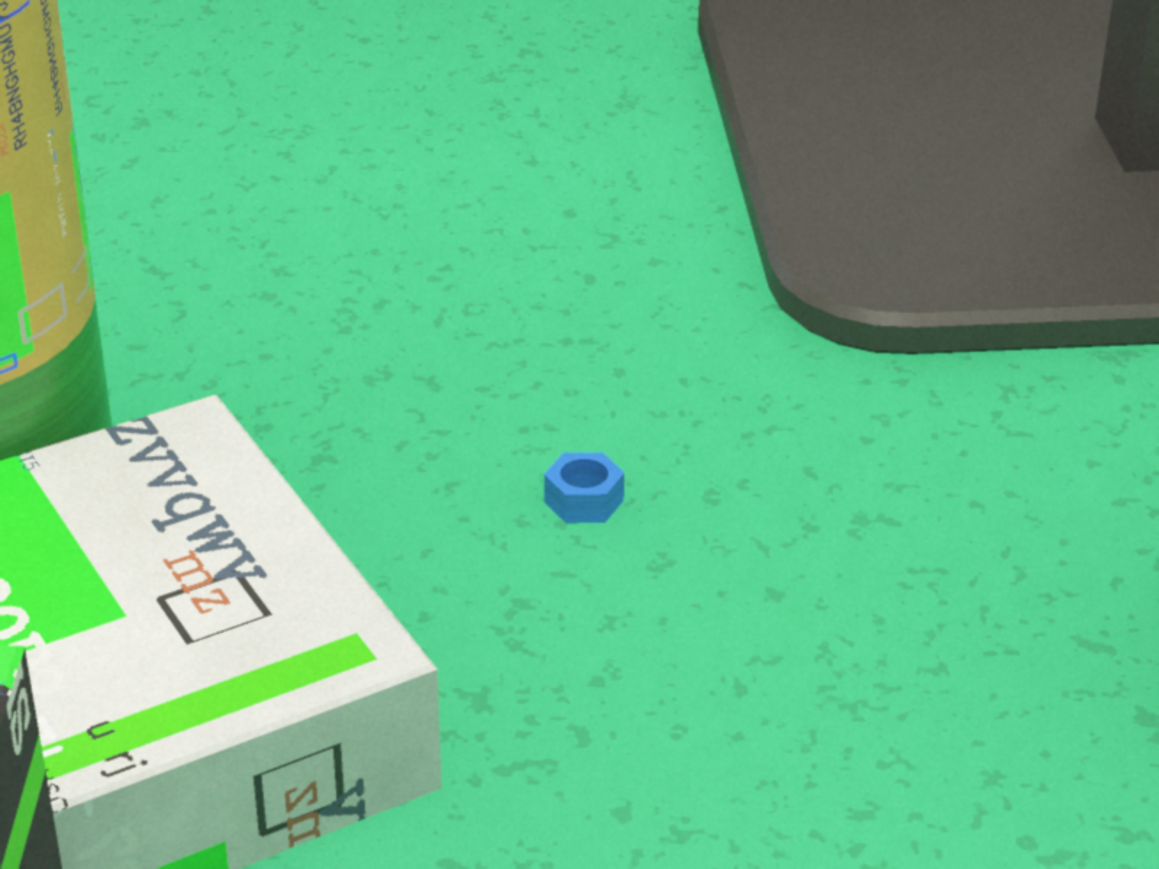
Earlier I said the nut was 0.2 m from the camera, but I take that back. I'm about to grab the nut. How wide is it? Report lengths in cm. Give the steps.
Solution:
Distance: about 43.9 cm
Opposite edges: (545, 487), (623, 487)
Apparent span = 623 - 545 = 78 px
Focal length: about 2400 px
Physical span = distance * apparent span / focal length = 43.9 * 78 / 2400 = 1.4 cm
